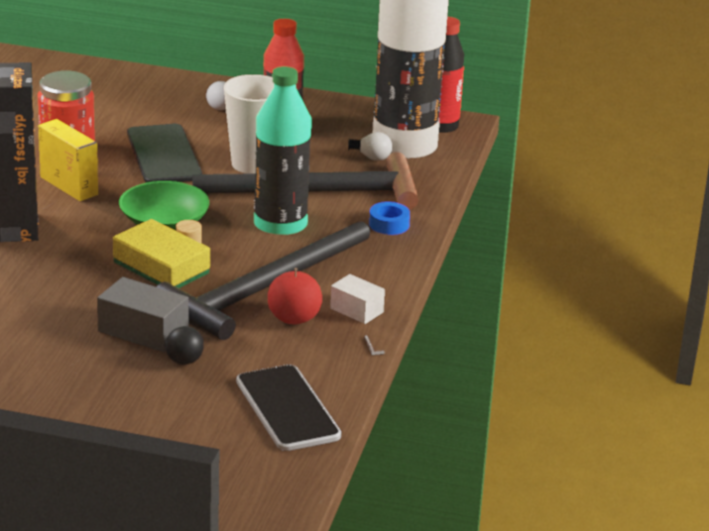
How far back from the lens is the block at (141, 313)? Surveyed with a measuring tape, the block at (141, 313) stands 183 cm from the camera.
183 cm.
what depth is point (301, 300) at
Roughly 186 cm.
